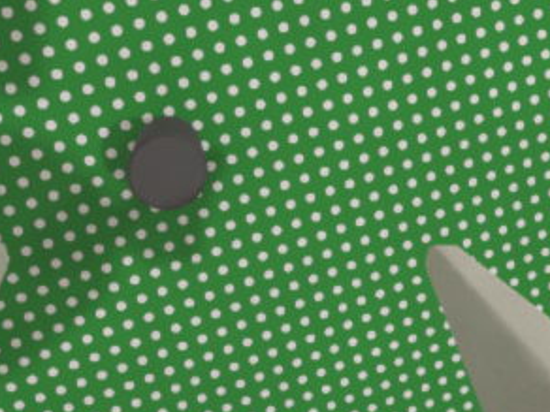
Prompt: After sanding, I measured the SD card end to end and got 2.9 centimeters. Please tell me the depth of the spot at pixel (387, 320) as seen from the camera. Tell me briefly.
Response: The spot at pixel (387, 320) sits about 24.1 centimeters away.

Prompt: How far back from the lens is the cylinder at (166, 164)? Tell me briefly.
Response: Its depth is about 15.4 centimeters.

